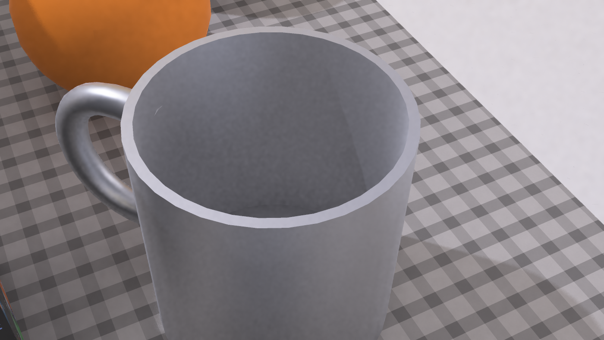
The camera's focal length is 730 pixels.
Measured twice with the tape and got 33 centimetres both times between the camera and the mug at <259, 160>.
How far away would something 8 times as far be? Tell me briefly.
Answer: That would be 264 centimetres.
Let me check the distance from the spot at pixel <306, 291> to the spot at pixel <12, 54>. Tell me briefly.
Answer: 28.8 centimetres
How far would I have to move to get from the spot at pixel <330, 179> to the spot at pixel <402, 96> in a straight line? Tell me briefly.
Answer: I get 8.3 centimetres.
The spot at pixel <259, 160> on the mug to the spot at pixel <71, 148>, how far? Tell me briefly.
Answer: Straight line: 8.2 centimetres.
